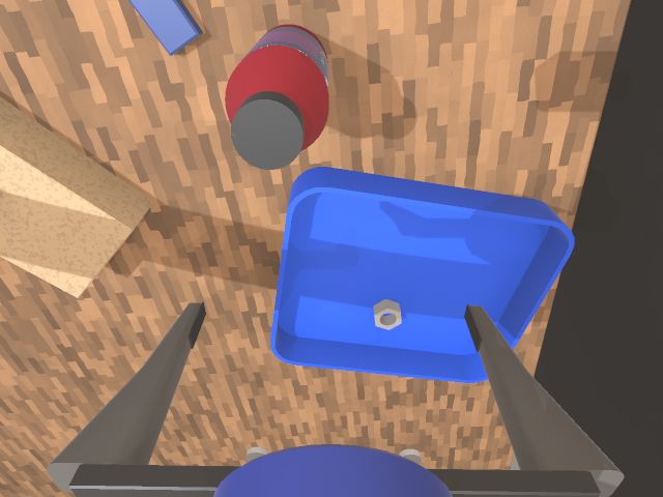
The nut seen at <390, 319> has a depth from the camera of 16 inches.
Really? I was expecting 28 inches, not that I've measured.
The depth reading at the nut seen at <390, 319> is 16 inches.
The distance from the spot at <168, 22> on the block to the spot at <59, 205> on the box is 6 inches.
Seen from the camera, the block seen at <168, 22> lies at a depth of 10 inches.
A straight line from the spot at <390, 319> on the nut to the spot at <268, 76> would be 11 inches long.
